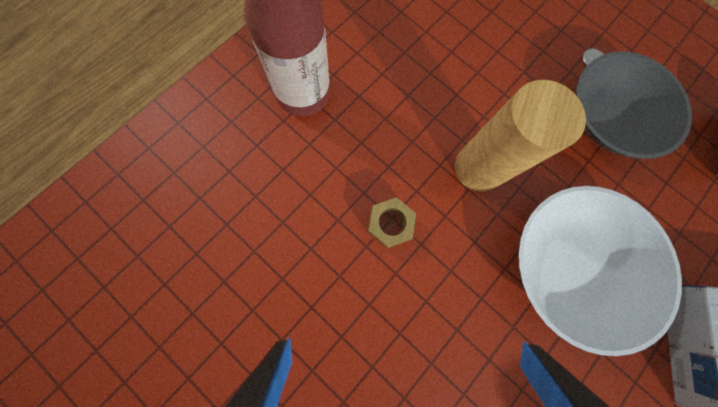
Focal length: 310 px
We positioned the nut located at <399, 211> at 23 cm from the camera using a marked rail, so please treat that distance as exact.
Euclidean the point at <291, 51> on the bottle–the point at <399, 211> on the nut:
13 cm.
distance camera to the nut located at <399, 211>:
23 cm.
